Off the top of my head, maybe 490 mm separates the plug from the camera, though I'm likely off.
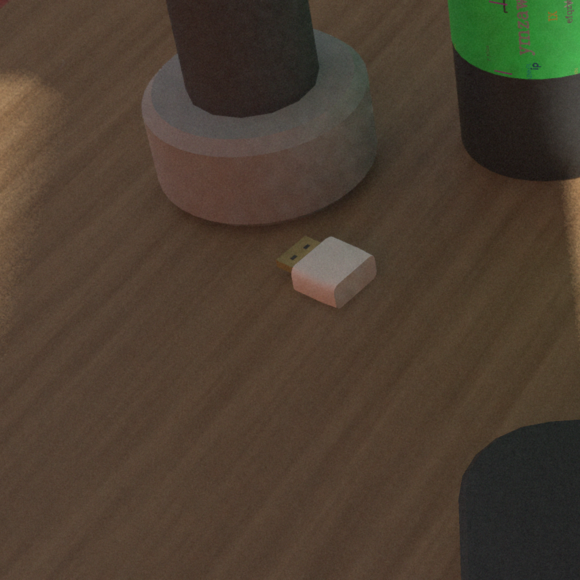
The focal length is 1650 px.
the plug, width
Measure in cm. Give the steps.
Distance from the camera ≈ 51.1 cm
Edge pixels: (286, 250), (364, 286)
Apparent span = sqrt((364 - 286)^2 + (286 - 250)^2) = 86 px
Real span = distance from the camera * apparent span / focal length = 51.1 * 86 / 1650 = 2.7 cm
